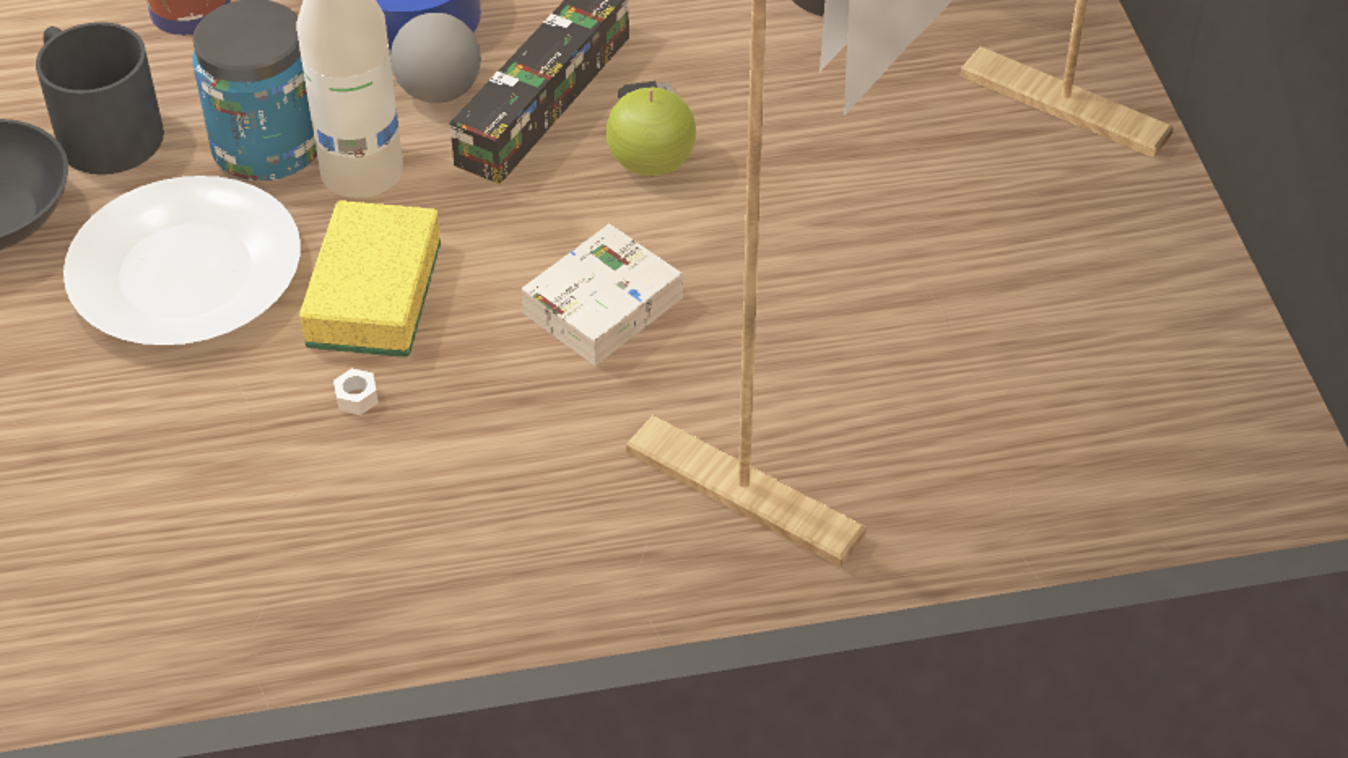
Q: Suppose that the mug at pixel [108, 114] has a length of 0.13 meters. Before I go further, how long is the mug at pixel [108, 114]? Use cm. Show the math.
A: Actual span = 13.0 cm (from the question)
No estimate is needed, so the answer is 13.0 cm.
